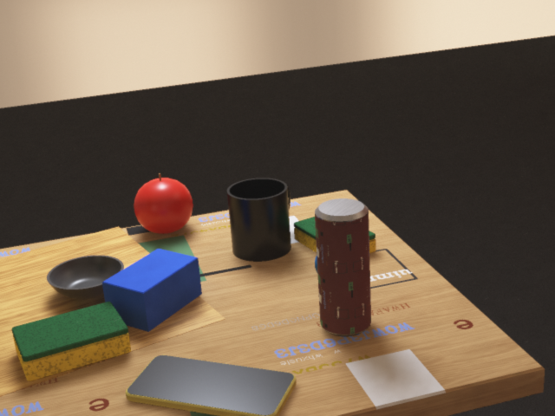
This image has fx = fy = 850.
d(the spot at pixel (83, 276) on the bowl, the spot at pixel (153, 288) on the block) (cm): 16.1
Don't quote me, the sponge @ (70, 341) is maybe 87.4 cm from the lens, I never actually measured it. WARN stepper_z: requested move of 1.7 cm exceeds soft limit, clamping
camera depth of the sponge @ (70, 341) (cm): 83.3
